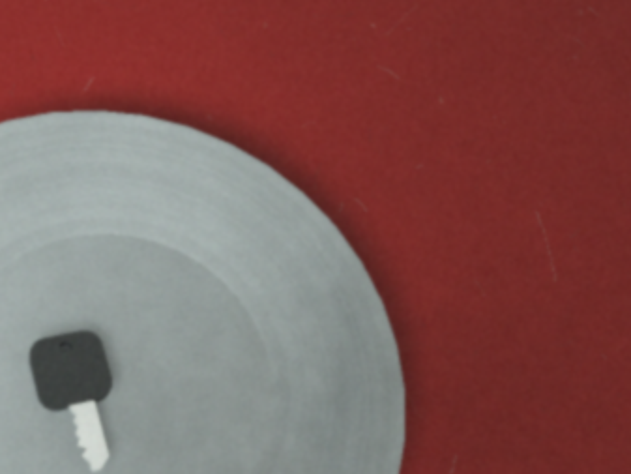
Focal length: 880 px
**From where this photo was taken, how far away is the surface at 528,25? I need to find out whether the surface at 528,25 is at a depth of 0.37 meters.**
0.44 meters

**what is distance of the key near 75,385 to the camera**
0.267 meters

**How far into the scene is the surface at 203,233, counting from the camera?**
0.309 meters

